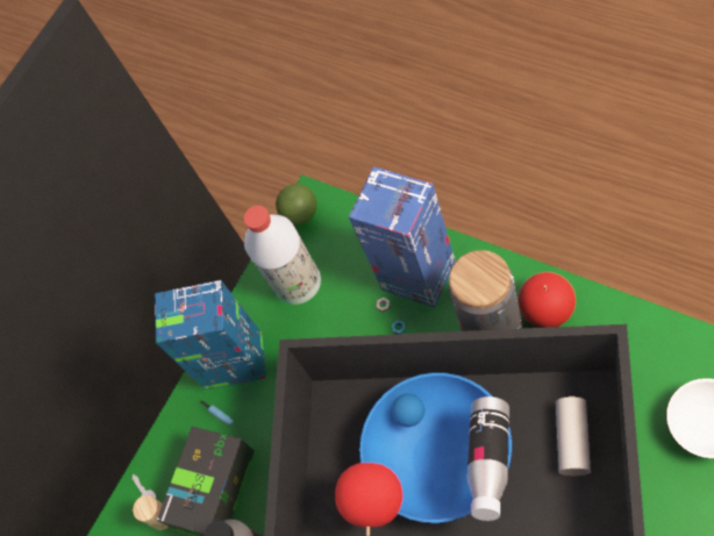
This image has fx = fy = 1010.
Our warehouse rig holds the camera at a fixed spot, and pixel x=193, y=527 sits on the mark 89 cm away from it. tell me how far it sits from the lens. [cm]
89 cm

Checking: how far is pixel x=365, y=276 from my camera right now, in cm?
100.8 cm

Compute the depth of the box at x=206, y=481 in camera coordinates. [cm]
90.6 cm

